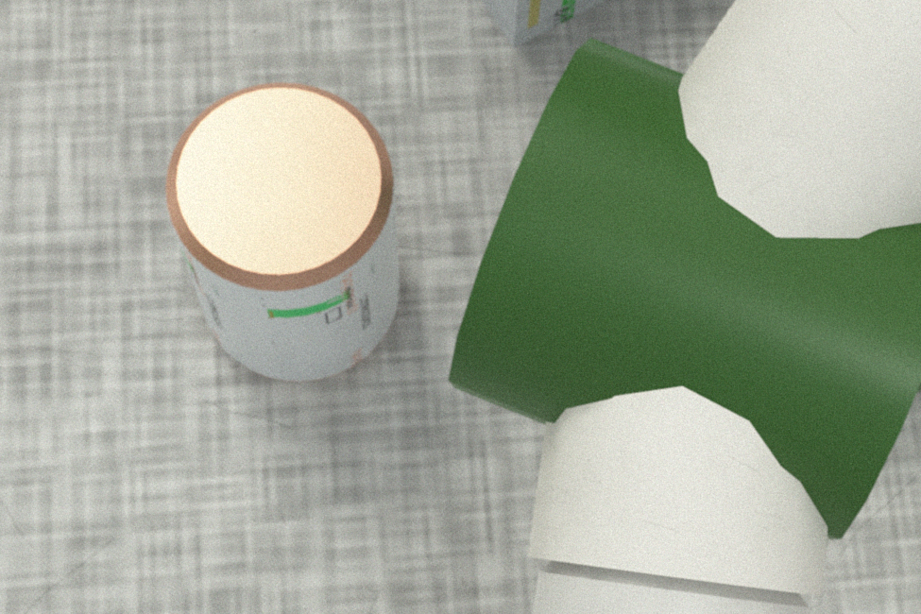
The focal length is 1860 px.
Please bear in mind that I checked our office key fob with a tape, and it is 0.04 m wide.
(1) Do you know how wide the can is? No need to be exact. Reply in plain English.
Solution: The can has a width of 0.07 m.
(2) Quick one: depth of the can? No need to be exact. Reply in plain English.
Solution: The distance between the lens and the can is 0.6 m.
